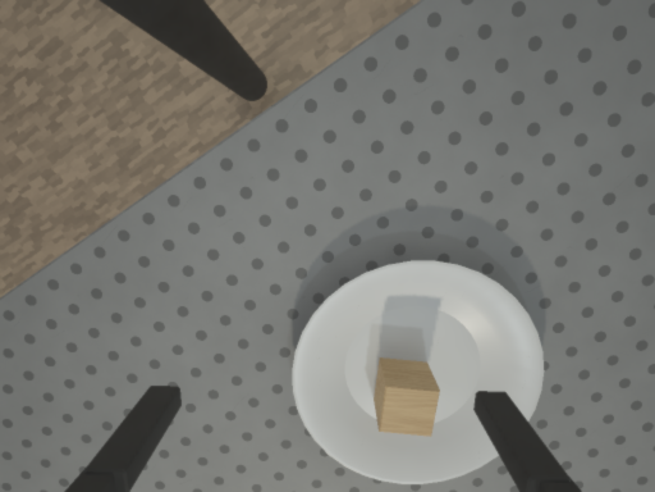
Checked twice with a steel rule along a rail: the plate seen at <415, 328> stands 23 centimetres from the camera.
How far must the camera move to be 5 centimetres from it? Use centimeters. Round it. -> 18 centimetres
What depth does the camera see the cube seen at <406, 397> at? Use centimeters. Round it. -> ~21 centimetres
